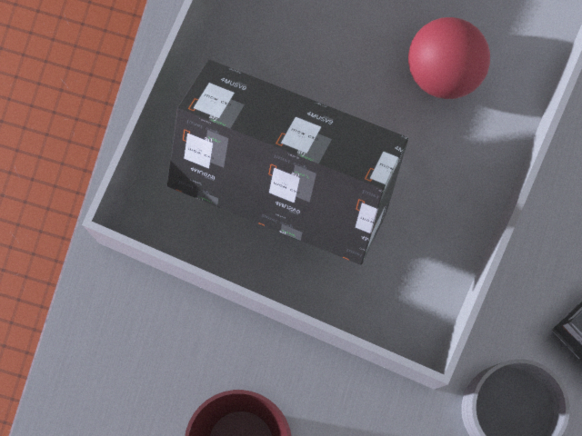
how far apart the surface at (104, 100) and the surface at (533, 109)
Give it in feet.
2.5 feet.
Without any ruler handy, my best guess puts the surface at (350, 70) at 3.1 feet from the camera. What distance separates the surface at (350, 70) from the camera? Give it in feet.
4.6 feet.
